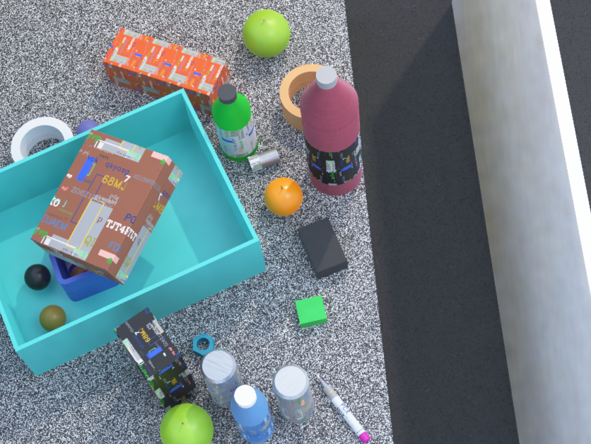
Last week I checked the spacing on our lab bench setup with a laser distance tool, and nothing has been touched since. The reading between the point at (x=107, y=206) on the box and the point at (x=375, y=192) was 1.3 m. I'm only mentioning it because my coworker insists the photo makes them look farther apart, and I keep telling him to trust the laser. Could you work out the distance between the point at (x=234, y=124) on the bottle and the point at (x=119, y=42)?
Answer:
The 3D distance between the point at (x=234, y=124) on the bottle and the point at (x=119, y=42) comes to 0.4 m.
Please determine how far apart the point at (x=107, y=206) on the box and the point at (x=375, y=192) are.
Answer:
The distance from the point at (x=107, y=206) on the box to the point at (x=375, y=192) is 1.3 m.
